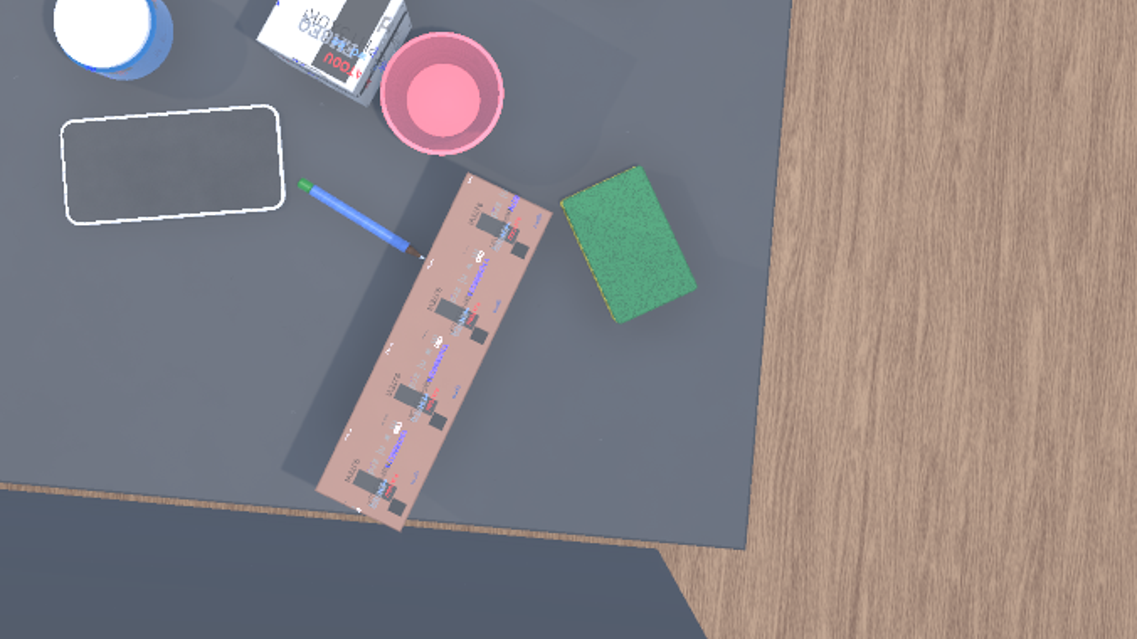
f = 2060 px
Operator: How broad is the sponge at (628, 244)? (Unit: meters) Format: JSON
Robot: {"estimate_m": 0.06}
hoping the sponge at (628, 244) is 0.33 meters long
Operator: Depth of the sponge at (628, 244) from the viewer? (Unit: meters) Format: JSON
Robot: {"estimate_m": 1.44}
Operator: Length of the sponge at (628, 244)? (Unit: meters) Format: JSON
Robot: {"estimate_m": 0.1}
